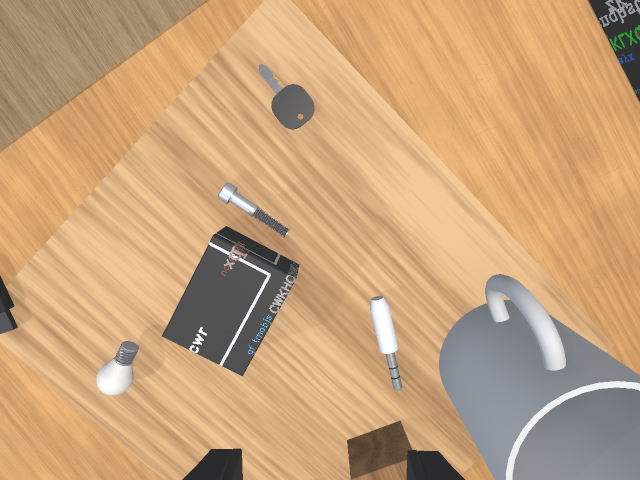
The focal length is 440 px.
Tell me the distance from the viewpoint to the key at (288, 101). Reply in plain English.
27.4 cm.
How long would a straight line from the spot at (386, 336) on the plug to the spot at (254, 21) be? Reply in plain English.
About 21.7 cm, straight-line.
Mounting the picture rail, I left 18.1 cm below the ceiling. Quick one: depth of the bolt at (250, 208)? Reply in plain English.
Depth: 28 cm.
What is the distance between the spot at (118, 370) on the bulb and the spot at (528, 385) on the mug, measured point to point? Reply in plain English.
24.7 cm or so.
